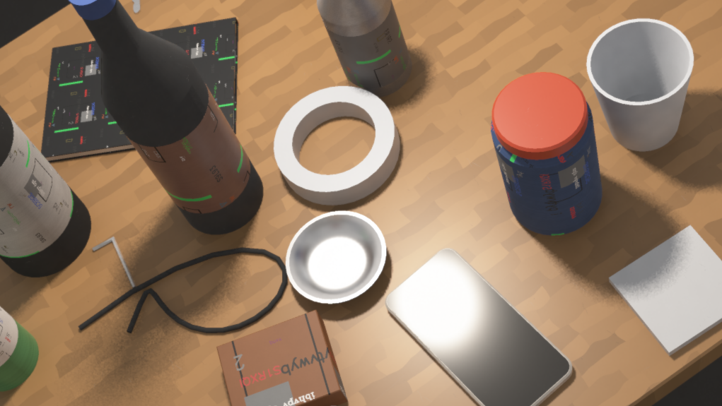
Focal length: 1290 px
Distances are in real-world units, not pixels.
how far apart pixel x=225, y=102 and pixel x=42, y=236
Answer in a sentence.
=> A string stretched from pixel x=225, y=102 to pixel x=42, y=236 would measure 21.1 centimetres.
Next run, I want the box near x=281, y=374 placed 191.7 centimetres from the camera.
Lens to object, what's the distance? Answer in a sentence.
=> The distance from the camera to the box near x=281, y=374 is 103.6 centimetres.
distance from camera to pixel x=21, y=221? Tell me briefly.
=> Along the camera's viewing axis, pixel x=21, y=221 is 109.1 centimetres out.
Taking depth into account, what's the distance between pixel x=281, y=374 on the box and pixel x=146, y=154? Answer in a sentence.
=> The direct distance between pixel x=281, y=374 on the box and pixel x=146, y=154 works out to 20.7 centimetres.
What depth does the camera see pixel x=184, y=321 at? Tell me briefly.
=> The camera sees pixel x=184, y=321 at a depth of 110.5 centimetres.
